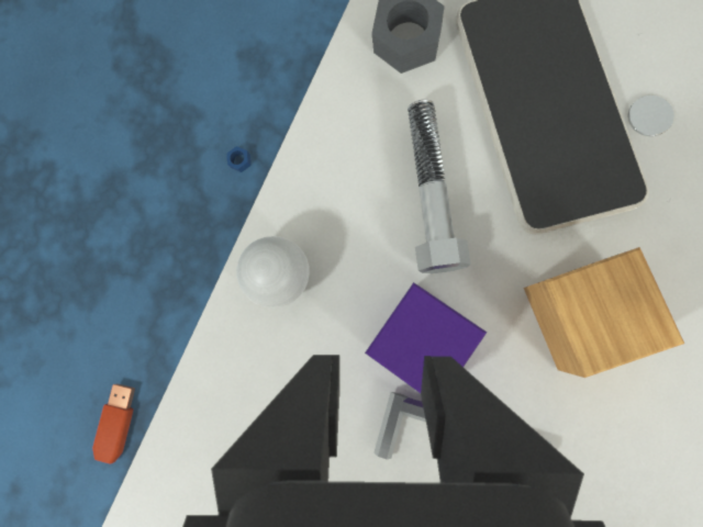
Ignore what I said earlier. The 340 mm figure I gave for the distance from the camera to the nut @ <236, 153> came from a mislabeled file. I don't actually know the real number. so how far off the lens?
Around 295 mm.
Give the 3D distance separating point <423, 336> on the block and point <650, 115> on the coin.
Around 185 mm.
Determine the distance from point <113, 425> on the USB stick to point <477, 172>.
Around 258 mm.
